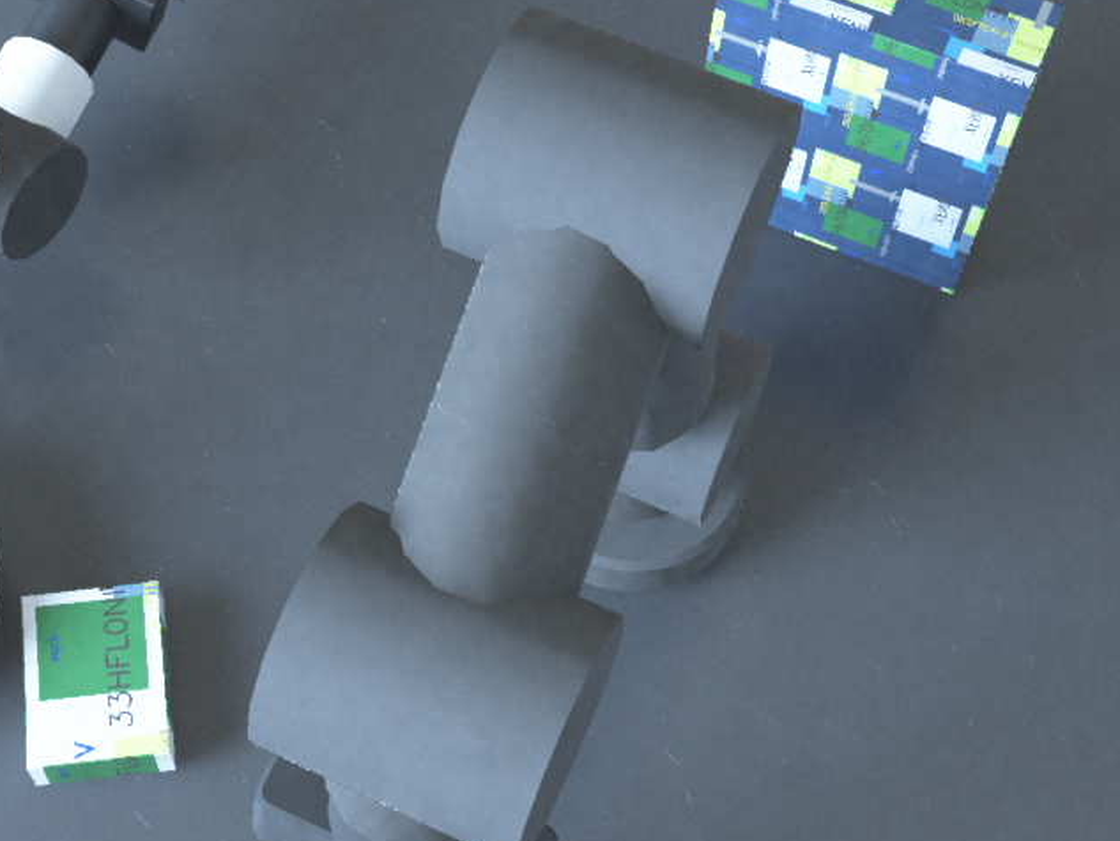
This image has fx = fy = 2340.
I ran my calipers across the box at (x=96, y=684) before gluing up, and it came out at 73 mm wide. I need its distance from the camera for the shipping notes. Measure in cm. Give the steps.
True size = 7.3 cm (from the question)
Edge pixels: (25, 688), (168, 678)
Apparent size = √((168 − 25)² + (688 − 678)²) = 143 px
Distance from the camera = focal length × true size / apparent size = 2340 × 7.3 / 143 = 119.5 cm
